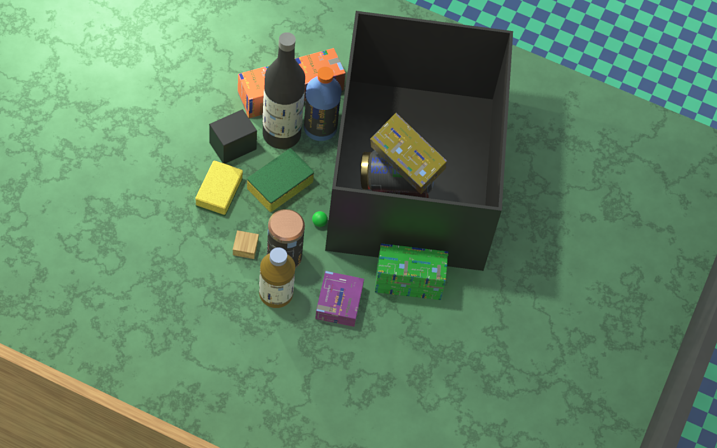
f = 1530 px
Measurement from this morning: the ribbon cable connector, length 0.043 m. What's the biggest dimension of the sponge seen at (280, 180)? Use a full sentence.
The span of the sponge seen at (280, 180) along its longest direction is 0.12 m.
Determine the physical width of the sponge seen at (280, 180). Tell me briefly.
Width-wise, the sponge seen at (280, 180) comes in at 0.08 m.
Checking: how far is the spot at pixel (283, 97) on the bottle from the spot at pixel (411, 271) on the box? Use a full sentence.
A string stretched from the spot at pixel (283, 97) on the bottle to the spot at pixel (411, 271) on the box would measure 0.4 m.
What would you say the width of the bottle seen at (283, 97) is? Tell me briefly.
Width-wise, the bottle seen at (283, 97) comes in at 0.07 m.
